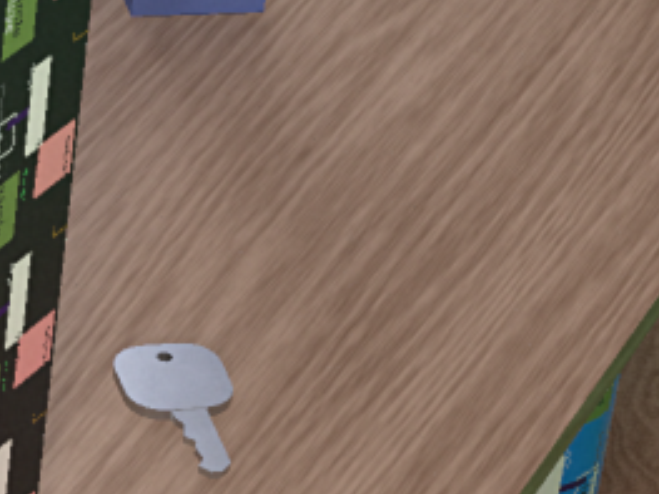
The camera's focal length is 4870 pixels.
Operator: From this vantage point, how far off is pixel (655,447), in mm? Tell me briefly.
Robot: That's 1474 millimeters.
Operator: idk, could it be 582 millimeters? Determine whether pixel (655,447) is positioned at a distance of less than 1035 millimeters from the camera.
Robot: Nope.
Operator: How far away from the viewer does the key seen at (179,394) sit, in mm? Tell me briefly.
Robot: Somewhere near 1170 millimeters.
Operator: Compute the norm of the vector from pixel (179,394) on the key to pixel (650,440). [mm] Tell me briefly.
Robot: Somewhere around 333 millimeters.
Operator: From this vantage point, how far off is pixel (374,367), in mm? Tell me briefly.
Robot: The depth is 1195 millimeters.
